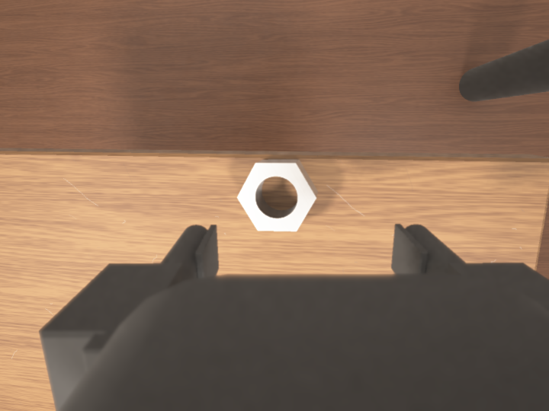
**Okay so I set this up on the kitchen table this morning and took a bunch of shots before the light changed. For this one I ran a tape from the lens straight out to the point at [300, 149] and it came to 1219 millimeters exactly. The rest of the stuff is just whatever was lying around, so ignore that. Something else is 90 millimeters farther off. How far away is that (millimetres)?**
1309 millimeters

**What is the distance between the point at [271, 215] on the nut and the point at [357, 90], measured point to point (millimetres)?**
1024 millimeters

